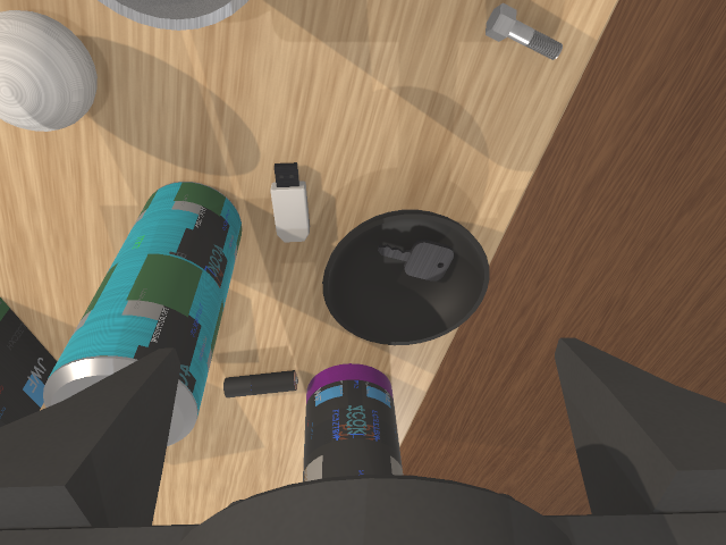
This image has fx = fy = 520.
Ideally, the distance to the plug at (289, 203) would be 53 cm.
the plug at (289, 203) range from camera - 28 cm.
